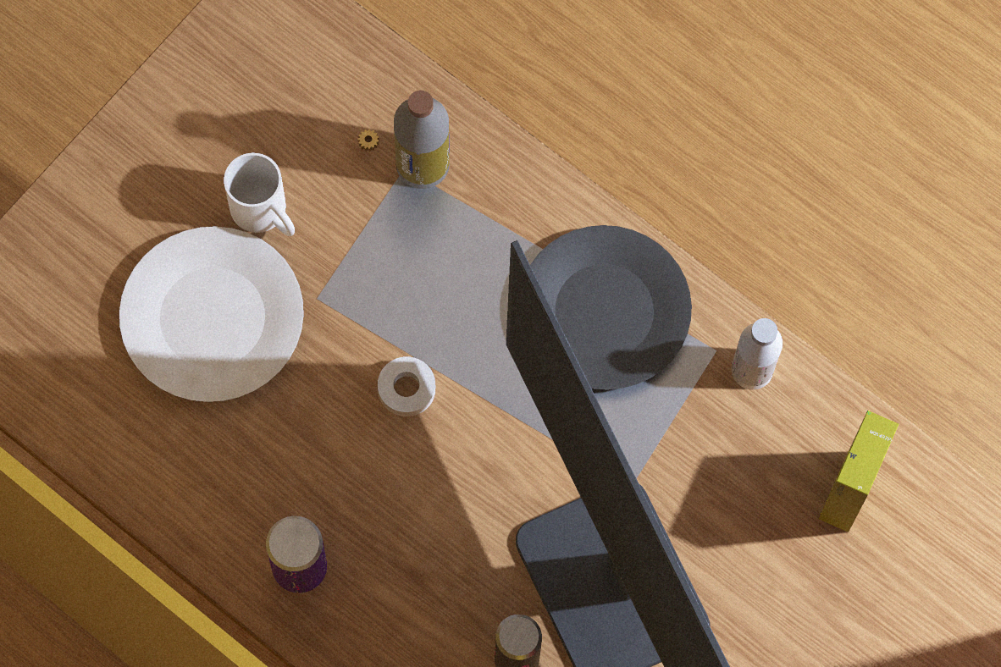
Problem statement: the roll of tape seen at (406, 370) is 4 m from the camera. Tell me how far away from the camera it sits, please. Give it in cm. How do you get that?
Depth = 400.0 cm (as stated)
Answer: 400.0 cm
